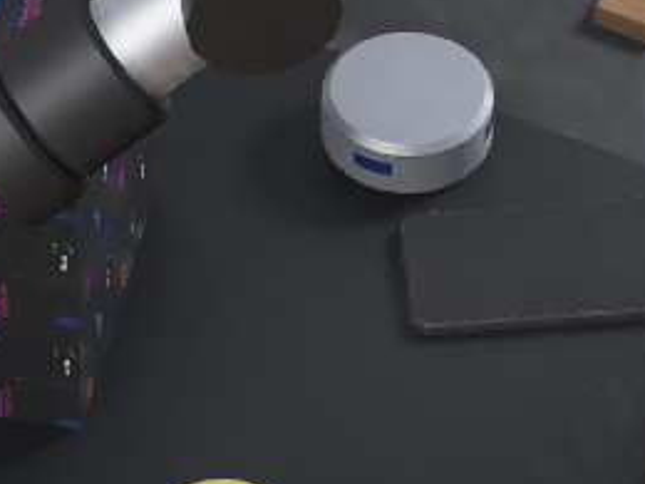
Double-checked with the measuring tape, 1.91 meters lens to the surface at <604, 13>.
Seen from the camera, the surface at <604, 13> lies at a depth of 1.91 meters.
